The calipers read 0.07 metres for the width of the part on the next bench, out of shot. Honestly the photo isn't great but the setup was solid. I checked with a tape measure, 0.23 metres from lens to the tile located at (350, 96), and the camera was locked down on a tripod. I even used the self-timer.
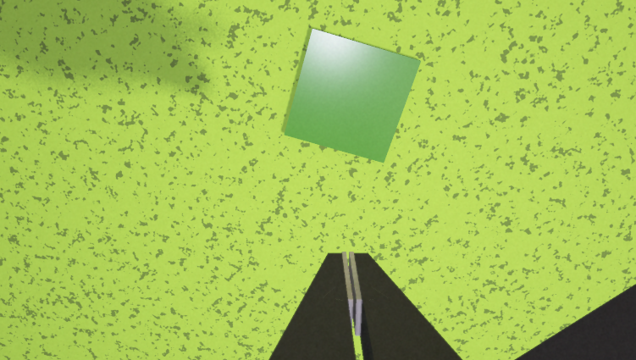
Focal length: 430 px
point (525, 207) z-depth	0.255 metres
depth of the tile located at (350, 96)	0.23 metres
